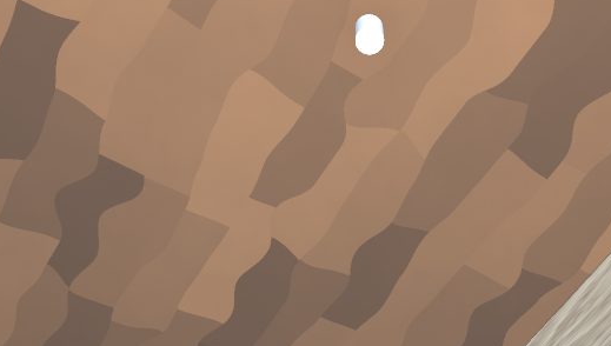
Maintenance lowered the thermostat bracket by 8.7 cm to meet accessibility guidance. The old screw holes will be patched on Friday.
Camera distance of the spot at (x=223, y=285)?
50.4 cm.
